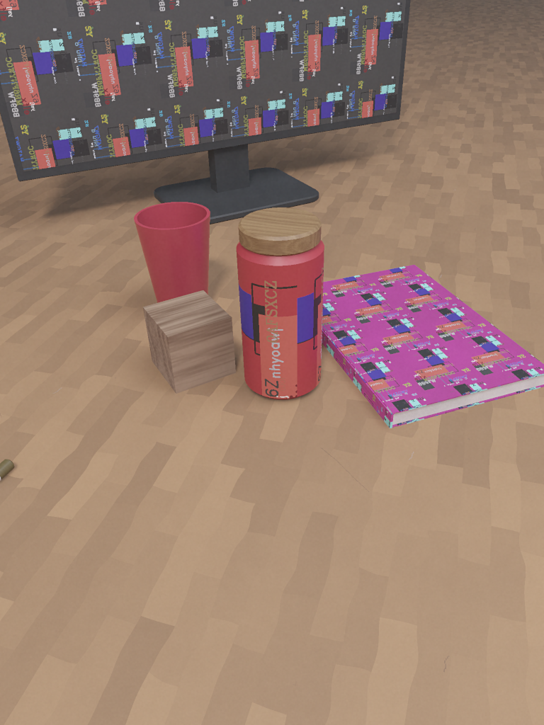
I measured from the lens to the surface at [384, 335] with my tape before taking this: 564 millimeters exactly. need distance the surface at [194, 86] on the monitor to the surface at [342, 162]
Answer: 348 millimeters
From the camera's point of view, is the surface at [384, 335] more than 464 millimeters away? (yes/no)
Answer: yes
